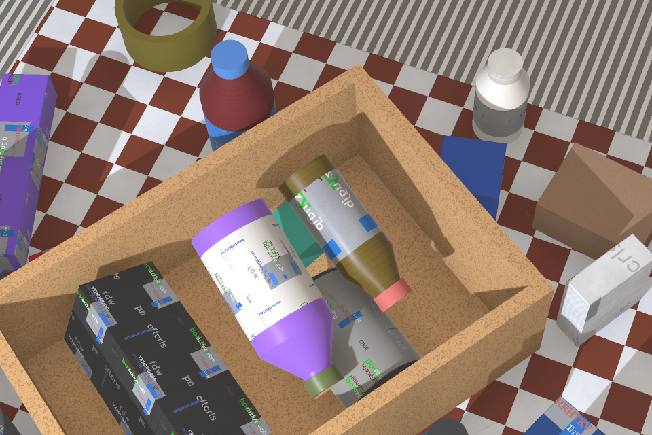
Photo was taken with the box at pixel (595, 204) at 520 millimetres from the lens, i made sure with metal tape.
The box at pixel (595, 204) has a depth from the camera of 520 millimetres.
